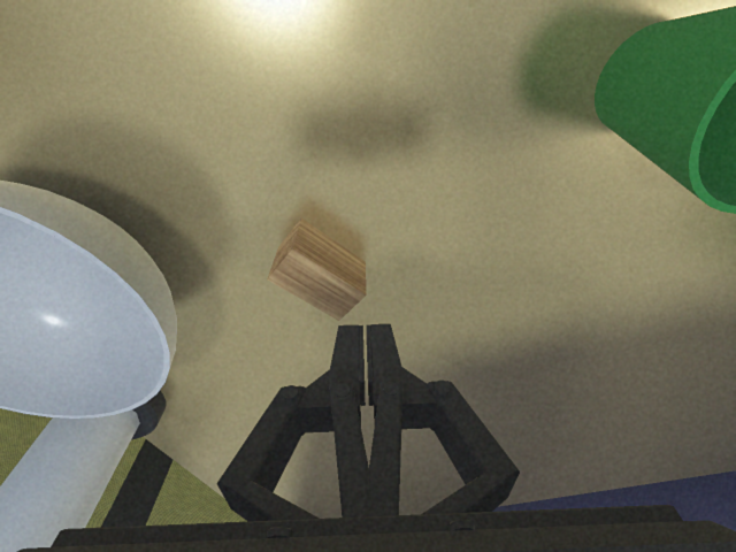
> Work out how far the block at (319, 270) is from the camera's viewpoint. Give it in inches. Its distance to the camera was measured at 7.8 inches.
7.8 inches
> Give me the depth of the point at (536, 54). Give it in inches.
about 6.7 inches
